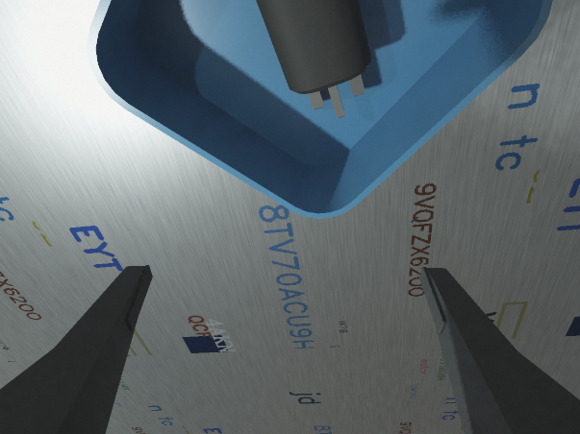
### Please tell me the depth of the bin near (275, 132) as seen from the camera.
The camera sees the bin near (275, 132) at a depth of 228 millimetres.

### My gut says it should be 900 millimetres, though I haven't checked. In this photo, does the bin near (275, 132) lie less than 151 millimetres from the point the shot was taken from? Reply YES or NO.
NO

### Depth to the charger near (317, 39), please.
Measured from the camera, the charger near (317, 39) is 164 millimetres away.

